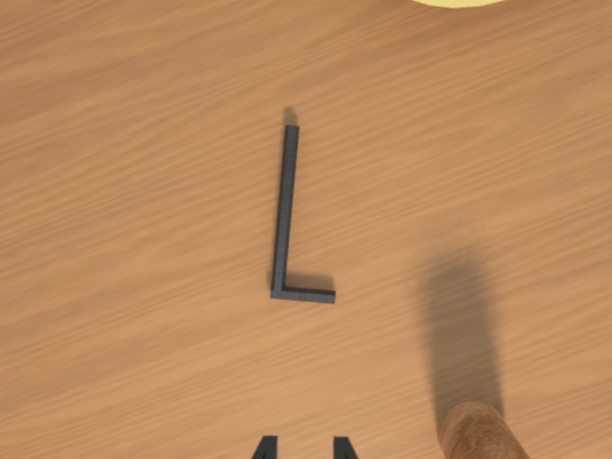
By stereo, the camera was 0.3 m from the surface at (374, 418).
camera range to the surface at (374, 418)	0.3 m
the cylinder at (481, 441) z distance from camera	0.26 m
